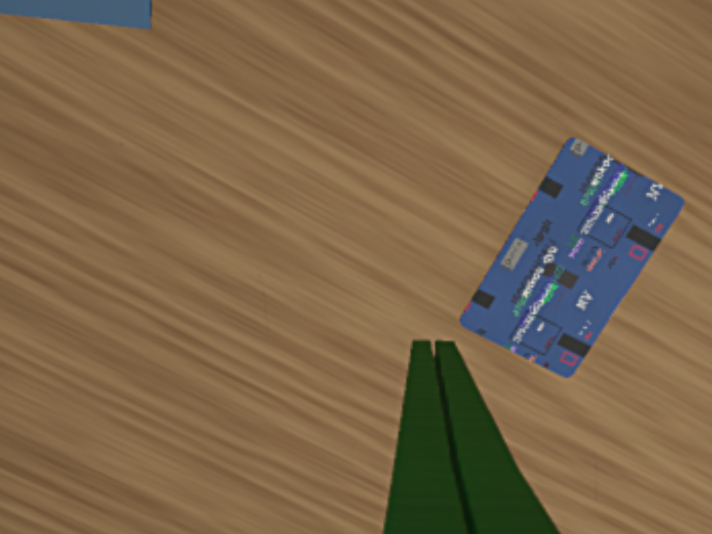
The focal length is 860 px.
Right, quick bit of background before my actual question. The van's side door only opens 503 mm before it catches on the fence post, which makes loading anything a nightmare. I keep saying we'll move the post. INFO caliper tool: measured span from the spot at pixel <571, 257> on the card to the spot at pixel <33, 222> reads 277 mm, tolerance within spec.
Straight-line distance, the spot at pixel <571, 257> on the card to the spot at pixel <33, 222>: 277 mm.
